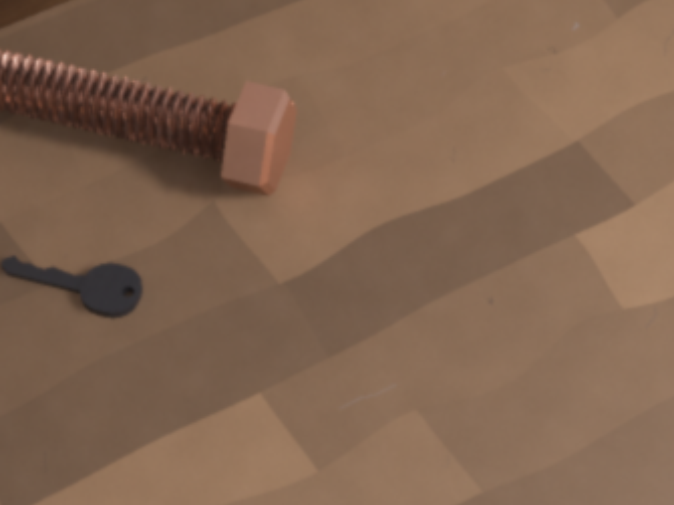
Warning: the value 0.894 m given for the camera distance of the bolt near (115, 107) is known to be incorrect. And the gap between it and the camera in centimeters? 60 cm
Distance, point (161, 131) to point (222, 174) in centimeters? 2.5 cm
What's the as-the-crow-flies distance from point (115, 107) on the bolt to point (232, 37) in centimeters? 6.7 cm
